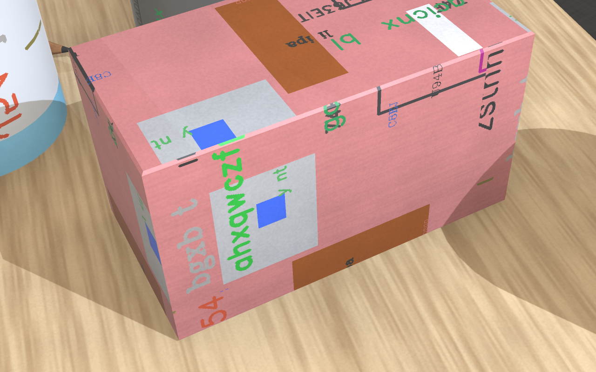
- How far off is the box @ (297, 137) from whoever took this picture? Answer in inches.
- 8.9in
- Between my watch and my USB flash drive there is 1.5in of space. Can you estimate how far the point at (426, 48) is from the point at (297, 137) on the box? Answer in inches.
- 1.9in
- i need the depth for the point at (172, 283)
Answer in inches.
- 9.4in
